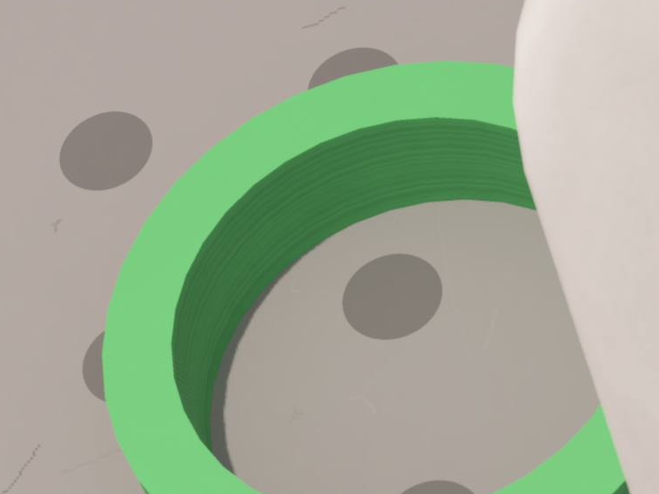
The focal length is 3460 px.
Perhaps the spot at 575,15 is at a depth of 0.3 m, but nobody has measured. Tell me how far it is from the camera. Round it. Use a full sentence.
The z-distance from the camera to the spot at 575,15 is 0.29 m.
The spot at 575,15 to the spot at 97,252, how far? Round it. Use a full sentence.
The vector from the spot at 575,15 to the spot at 97,252 has a length of 0.32 m.
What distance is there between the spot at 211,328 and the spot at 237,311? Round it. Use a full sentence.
A string stretched from the spot at 211,328 to the spot at 237,311 would measure 0.01 m.
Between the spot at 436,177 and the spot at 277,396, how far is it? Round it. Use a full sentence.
Going straight from the spot at 277,396 to the spot at 436,177 covers 0.05 m.
